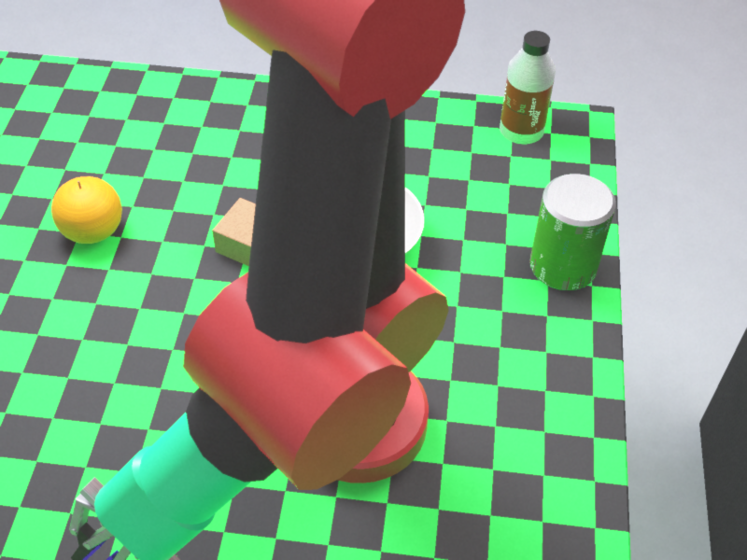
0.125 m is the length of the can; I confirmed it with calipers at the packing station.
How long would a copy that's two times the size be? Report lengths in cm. 25
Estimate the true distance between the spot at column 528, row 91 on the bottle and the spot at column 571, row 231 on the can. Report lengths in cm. 23.2
